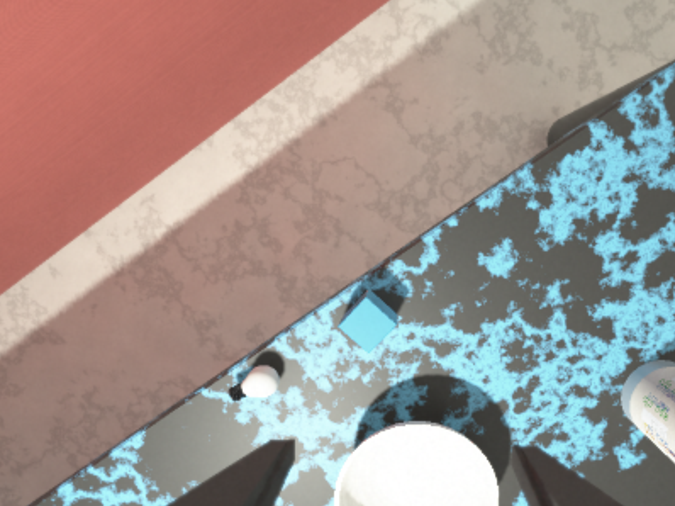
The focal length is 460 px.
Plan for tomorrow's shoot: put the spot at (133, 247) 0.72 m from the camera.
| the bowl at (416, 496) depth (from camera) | 0.363 m. |
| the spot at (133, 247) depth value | 1.069 m. |
